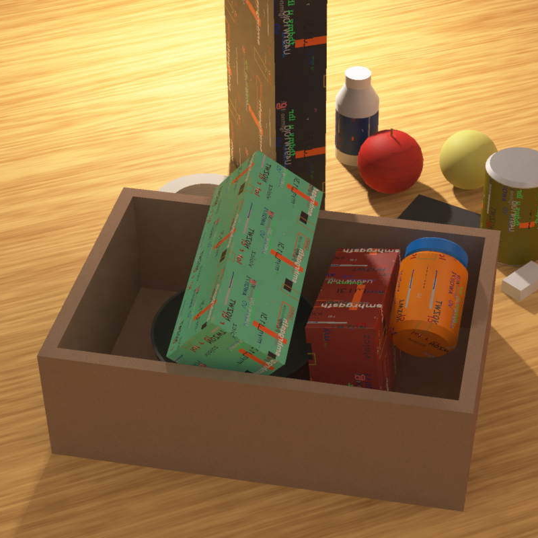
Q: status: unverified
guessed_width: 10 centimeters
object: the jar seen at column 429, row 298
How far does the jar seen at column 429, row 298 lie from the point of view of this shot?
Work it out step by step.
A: True size ≈ 6.3 cm
Edges: (396, 291), (463, 303)
Apparent size = sqrt((463 - 396)^2 + (303 - 291)^2) = 68 px
Focal length ≈ 1450 px
Depth = focal length * true size / apparent size = 1450 * 6.3 / 68 = 134.3 cm
